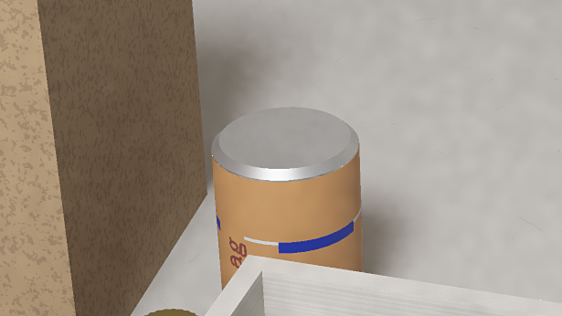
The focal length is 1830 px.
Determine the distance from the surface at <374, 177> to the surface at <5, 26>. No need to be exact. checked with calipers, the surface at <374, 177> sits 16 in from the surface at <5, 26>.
16 in
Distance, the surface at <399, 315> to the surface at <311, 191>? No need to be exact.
4 in
